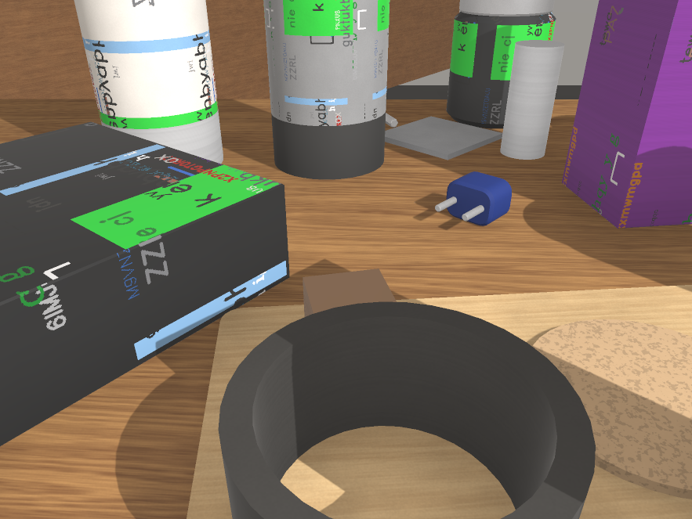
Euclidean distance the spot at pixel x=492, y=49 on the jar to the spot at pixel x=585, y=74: 14cm
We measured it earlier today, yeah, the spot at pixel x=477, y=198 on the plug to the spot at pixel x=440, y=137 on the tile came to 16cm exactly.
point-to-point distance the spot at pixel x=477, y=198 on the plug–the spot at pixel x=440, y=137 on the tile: 16cm
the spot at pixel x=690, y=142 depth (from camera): 31cm
